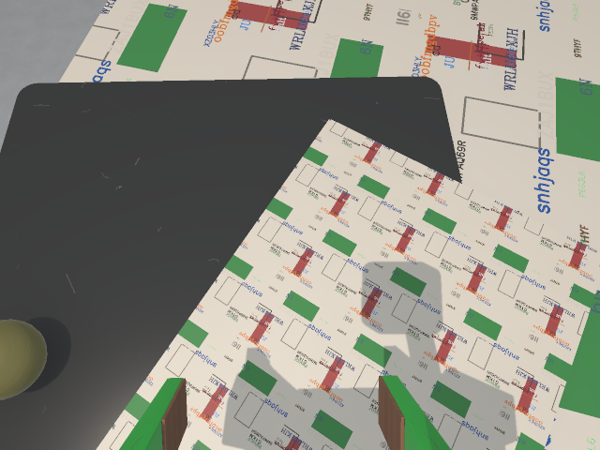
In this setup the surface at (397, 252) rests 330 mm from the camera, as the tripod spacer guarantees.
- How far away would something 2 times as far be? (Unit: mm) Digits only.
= 660
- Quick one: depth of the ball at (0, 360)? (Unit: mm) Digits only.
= 237
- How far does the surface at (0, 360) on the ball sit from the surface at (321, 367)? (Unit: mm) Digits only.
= 213
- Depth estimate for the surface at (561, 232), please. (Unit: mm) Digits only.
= 347
